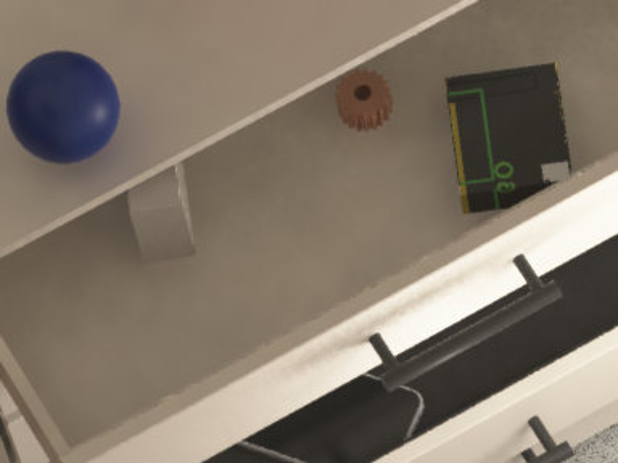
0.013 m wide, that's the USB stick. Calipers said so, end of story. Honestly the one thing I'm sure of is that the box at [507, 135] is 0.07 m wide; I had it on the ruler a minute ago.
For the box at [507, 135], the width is 0.07 m.
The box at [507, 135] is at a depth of 3.62 m.
